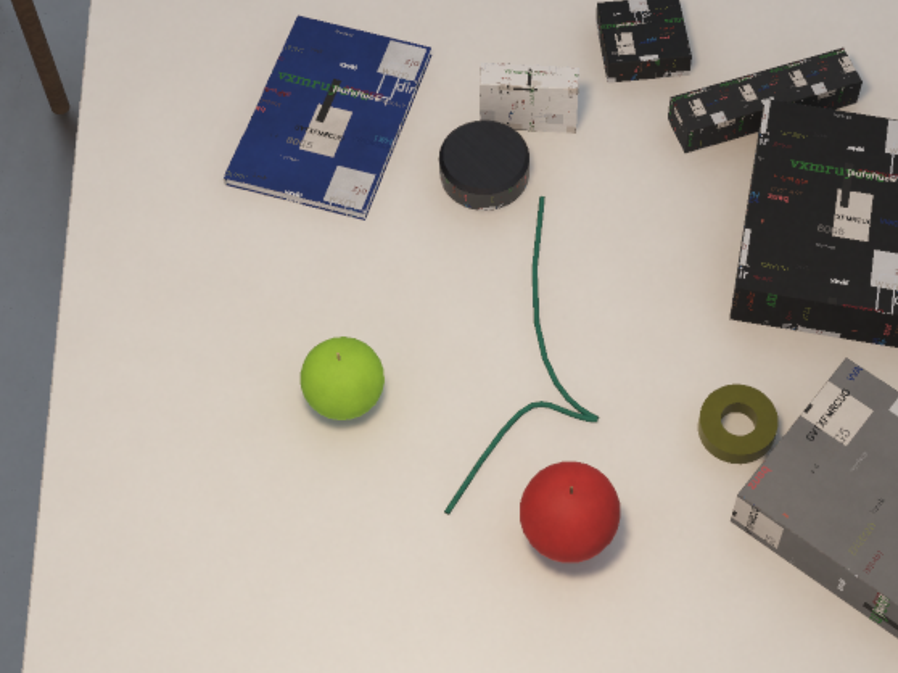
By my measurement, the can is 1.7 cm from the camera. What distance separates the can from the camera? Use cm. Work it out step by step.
1.7 cm can't be right, so I'll go by the picture.
Actual size ≈ 8.2 cm
Endpoints: (440, 165), (528, 165)
Size in the image = 528 - 440 = 88 px
Focal length ≈ 1780 px
Distance from the camera = focal length × actual size / size in the image = 1780 × 8.2 / 88 = 165.9 cm
